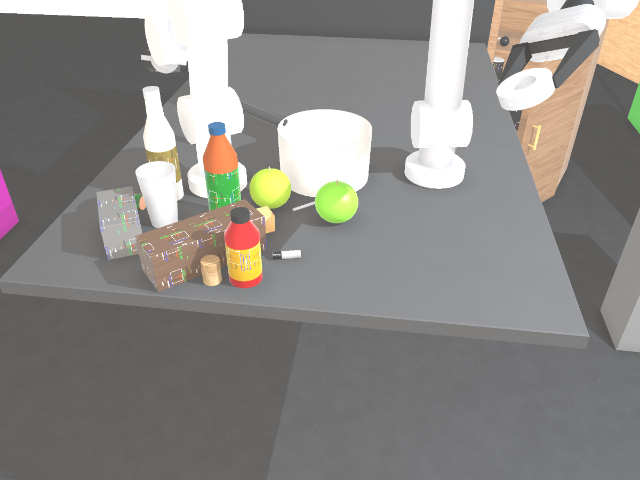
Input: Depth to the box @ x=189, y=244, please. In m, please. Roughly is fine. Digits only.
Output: 0.93
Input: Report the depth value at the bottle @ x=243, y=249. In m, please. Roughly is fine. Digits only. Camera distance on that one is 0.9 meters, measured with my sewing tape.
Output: 0.9
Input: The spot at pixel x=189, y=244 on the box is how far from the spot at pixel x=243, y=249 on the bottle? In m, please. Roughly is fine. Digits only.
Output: 0.1
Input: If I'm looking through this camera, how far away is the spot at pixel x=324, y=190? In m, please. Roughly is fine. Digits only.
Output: 1.07
